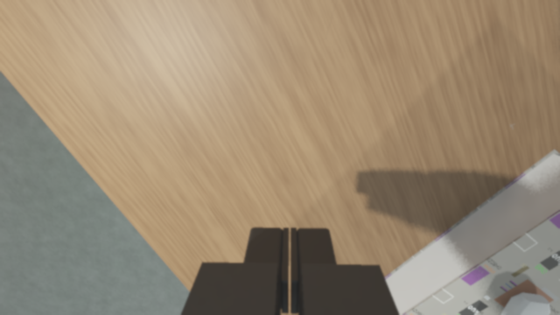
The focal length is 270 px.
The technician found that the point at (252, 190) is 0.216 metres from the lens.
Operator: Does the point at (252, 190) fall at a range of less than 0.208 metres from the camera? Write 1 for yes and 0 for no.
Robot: 0
